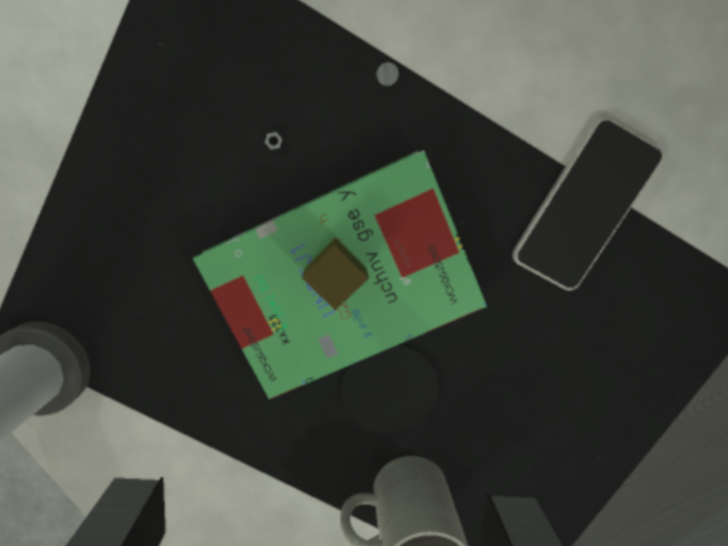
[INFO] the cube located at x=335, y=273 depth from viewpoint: 37 centimeters
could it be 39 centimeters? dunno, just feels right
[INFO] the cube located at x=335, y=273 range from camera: 37 centimeters
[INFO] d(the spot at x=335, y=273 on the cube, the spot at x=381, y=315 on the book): 7 centimeters
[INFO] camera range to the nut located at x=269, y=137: 40 centimeters
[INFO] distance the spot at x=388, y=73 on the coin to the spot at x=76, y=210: 30 centimeters
